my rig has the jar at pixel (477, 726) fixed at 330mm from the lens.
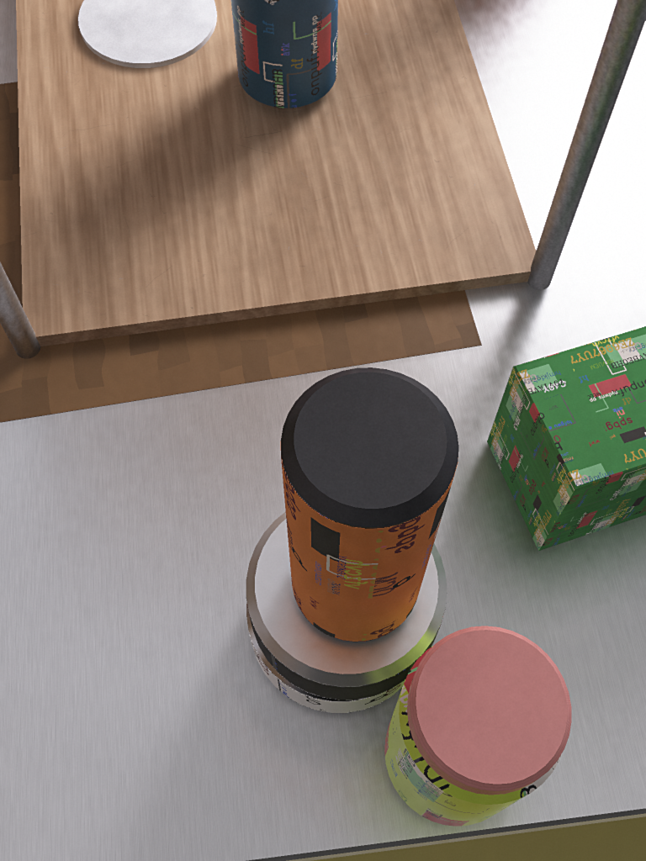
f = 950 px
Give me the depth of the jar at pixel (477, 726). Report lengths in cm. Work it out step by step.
Depth ≈ 33.0 cm, as given
Answer: 33.0 cm
